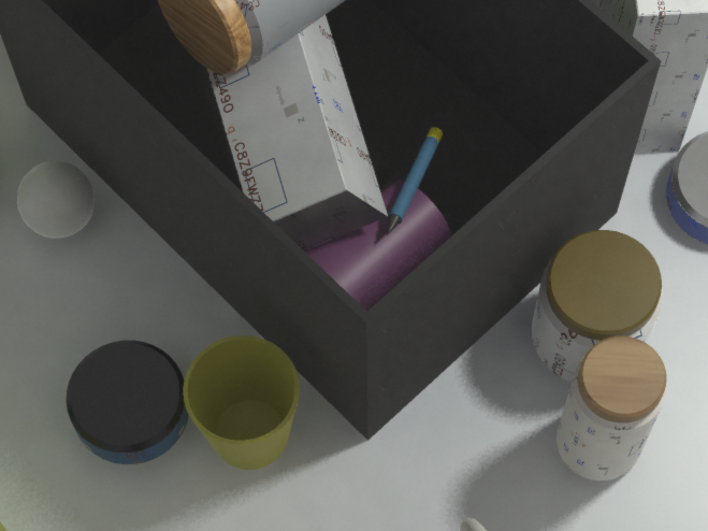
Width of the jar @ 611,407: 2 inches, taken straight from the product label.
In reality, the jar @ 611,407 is 2 inches wide.
